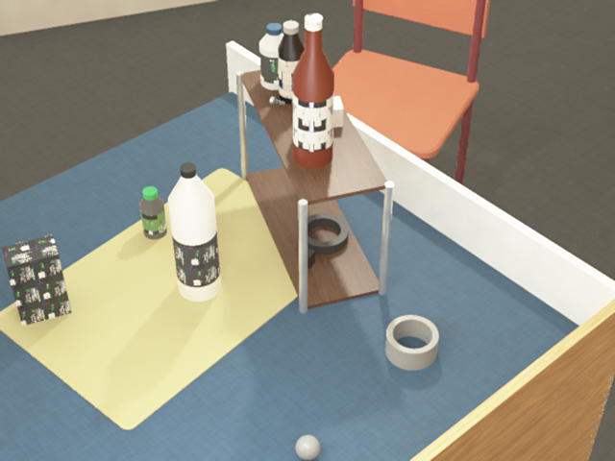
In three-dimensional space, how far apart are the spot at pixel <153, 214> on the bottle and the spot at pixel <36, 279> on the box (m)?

About 0.3 m, straight-line.

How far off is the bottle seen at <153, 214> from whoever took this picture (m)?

It's roughly 2.2 m from the lens.

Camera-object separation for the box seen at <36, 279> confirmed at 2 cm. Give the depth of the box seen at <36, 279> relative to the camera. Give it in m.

That 2 cm doesn't fit this picture. I'd estimate 2 m.

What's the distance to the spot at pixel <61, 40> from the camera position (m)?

4.2 m or so.

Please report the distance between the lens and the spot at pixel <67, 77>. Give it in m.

I'd say 4 m.

